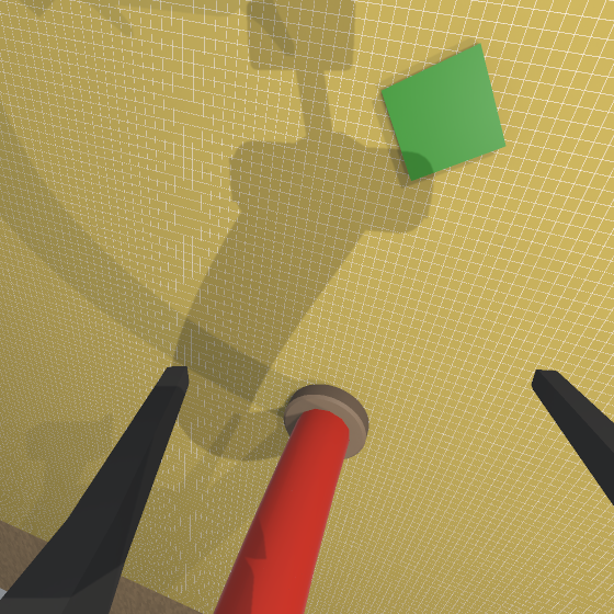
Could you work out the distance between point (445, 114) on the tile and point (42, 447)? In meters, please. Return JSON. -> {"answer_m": 0.744}
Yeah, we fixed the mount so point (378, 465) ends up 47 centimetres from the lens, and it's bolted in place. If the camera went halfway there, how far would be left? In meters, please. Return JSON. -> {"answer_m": 0.235}
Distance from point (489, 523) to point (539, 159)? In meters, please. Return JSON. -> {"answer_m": 0.376}
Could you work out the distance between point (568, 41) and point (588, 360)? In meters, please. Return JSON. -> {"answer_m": 0.23}
